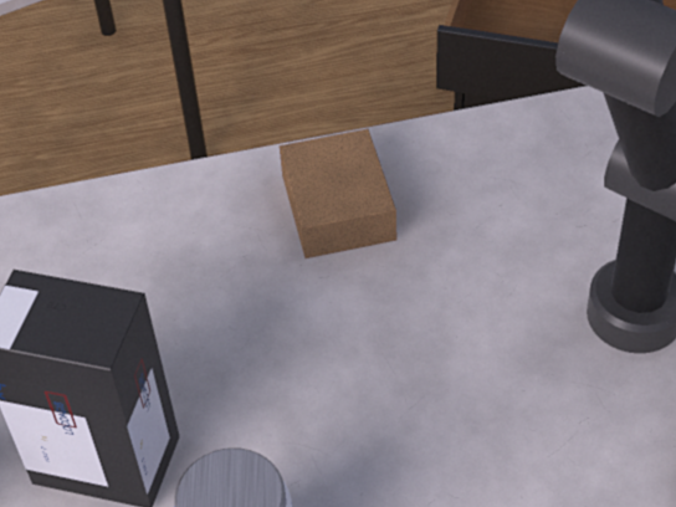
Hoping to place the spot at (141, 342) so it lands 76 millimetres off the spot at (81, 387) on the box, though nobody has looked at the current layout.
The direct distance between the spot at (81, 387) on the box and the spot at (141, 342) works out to 50 millimetres.
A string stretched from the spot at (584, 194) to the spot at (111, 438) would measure 471 millimetres.
